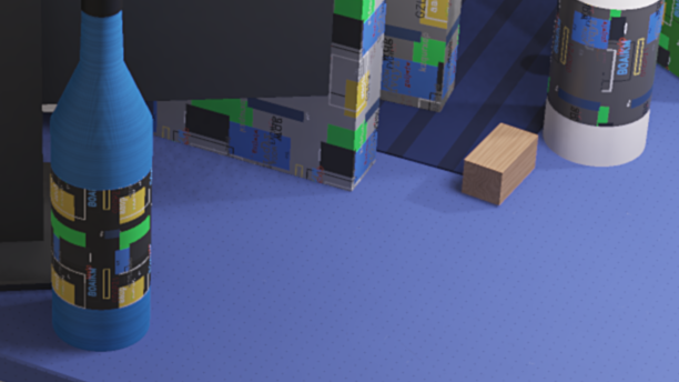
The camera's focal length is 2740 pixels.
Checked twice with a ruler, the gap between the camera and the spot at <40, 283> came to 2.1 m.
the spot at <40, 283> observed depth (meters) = 2.1
